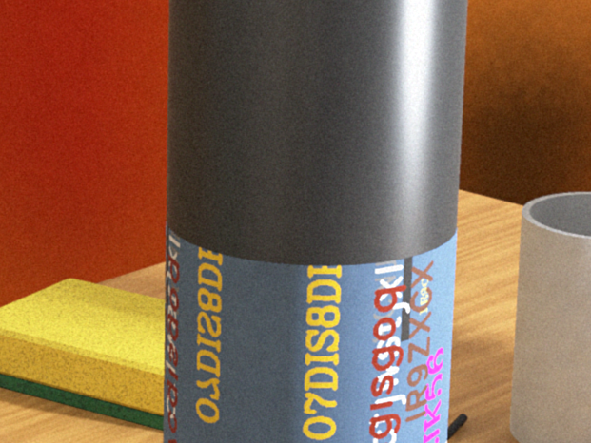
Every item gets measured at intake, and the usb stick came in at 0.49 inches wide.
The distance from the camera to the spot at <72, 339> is 38 inches.
